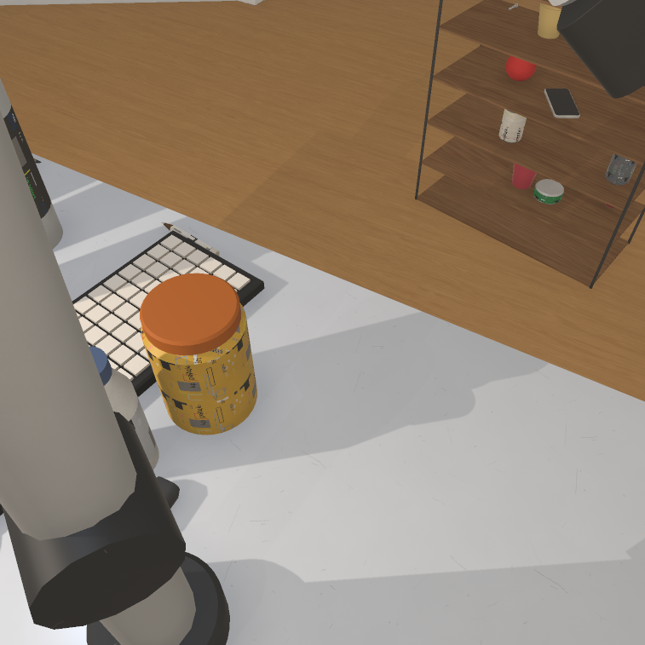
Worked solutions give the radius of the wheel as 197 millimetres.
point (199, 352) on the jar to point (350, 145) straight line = 2033 millimetres
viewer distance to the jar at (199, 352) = 457 millimetres
